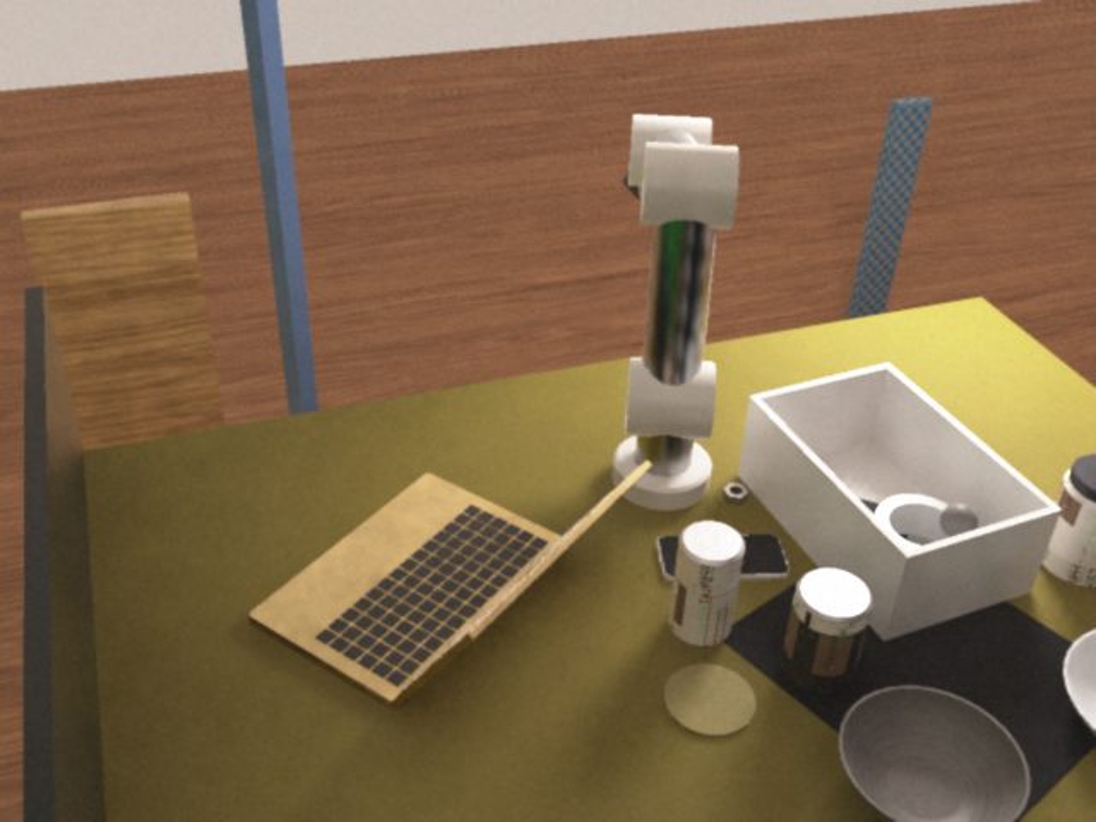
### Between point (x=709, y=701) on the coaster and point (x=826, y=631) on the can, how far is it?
13.7 centimetres

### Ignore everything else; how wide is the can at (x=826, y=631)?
7.1 centimetres

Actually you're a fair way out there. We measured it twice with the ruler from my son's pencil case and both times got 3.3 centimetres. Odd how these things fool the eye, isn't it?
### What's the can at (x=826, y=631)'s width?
3.3 centimetres

